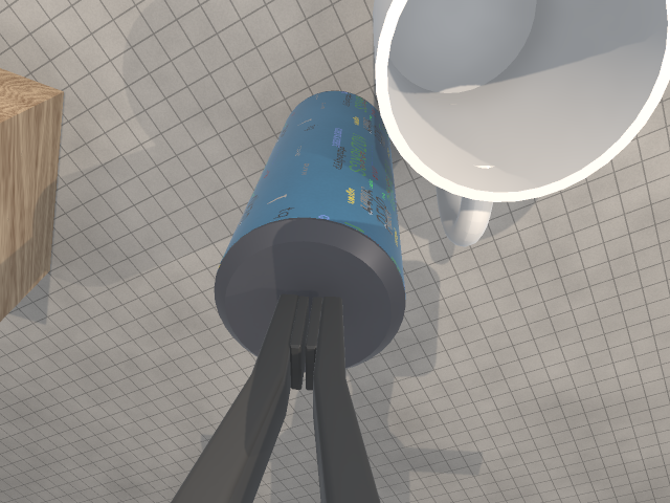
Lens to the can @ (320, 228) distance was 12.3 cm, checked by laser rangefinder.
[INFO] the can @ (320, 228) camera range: 12.3 cm.
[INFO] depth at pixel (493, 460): 36.9 cm.
